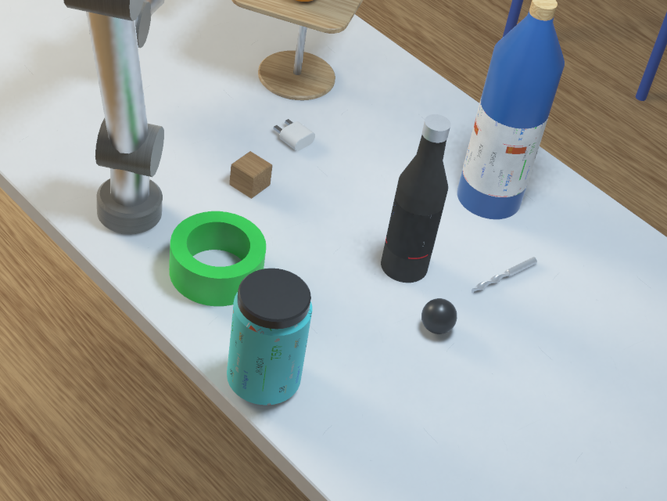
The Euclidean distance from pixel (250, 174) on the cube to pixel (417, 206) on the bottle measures 0.25 m.
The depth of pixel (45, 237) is 2.53 m.
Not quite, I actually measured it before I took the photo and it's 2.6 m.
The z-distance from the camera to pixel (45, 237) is 2.6 m.
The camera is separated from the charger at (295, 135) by 1.71 m.
